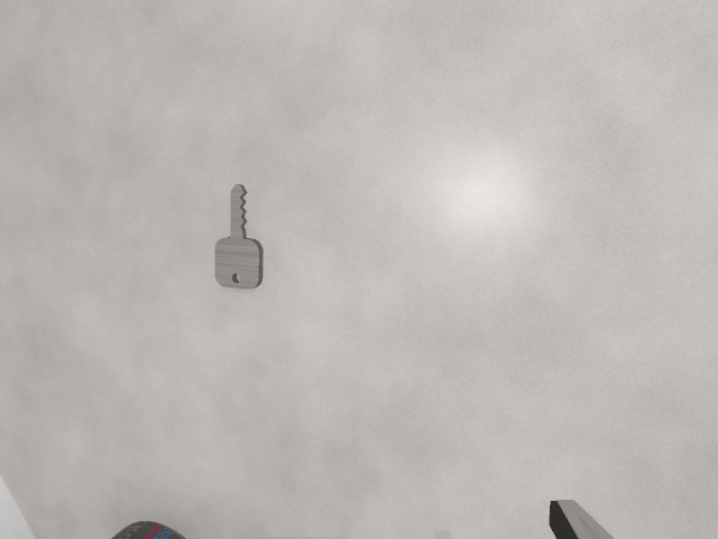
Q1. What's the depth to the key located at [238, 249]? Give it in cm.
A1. 21.4 cm.

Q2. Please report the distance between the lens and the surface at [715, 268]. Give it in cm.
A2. 16.6 cm.

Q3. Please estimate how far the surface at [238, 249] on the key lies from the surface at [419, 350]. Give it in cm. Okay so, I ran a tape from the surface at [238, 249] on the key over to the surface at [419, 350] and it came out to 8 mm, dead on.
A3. Roughly 8 cm. The 8 mm figure must have the wrong number or unit.

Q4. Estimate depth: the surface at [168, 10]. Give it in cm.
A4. 21.3 cm.

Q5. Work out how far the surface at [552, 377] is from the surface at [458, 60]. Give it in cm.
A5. 11.2 cm.

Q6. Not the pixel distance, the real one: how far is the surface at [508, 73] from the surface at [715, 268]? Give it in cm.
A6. 8.8 cm.

